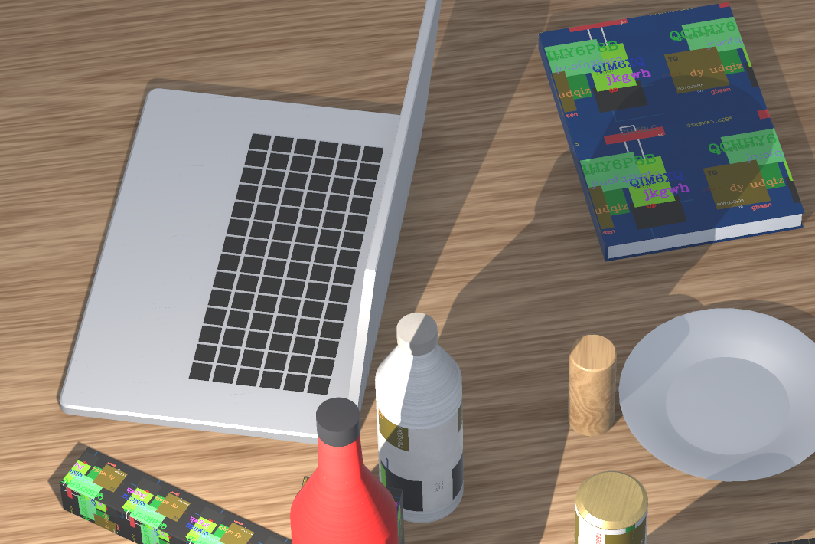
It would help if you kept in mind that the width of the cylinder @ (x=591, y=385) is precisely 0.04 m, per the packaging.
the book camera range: 3.37 m.
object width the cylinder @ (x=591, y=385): 0.04 m.
